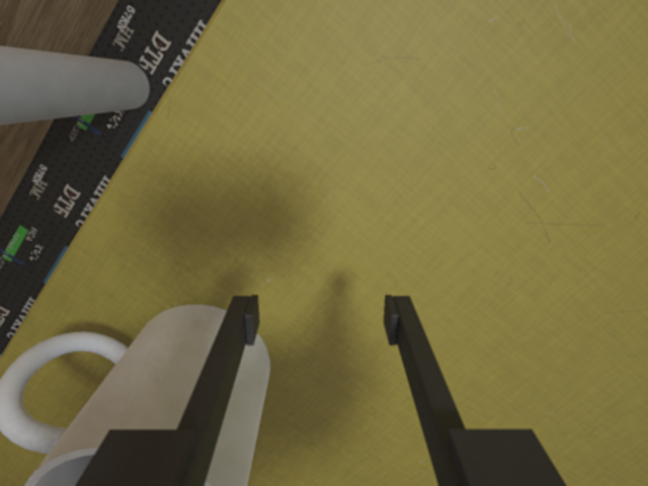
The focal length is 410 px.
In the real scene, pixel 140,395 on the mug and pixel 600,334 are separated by 25.3 centimetres, point to point.
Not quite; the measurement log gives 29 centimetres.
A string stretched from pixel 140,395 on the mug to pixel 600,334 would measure 29 centimetres.
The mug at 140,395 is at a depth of 19.4 centimetres.
